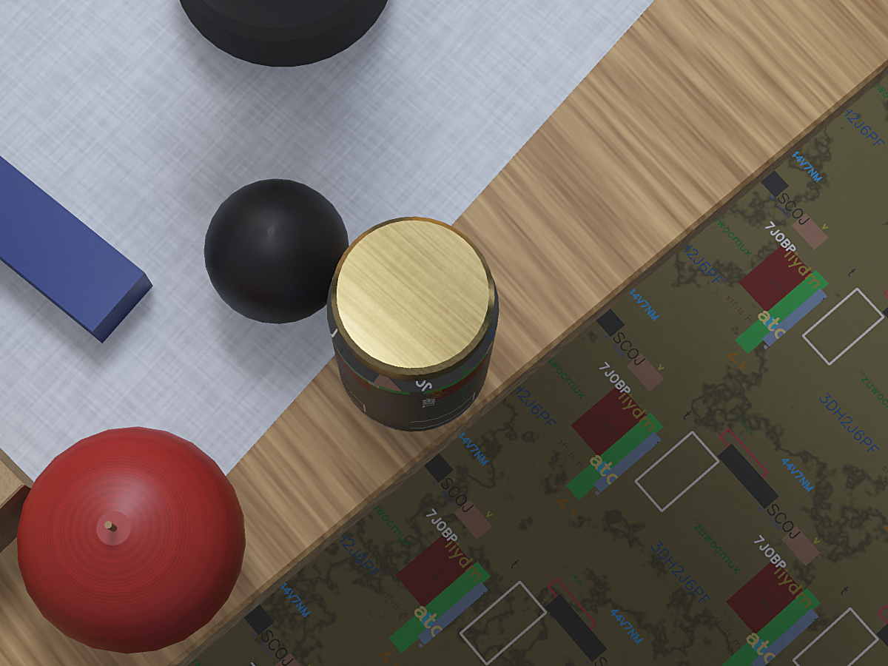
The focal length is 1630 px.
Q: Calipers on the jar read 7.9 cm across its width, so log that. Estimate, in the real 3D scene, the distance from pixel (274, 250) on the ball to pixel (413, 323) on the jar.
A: It comes to 11 cm.
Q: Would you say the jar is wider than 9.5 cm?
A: no
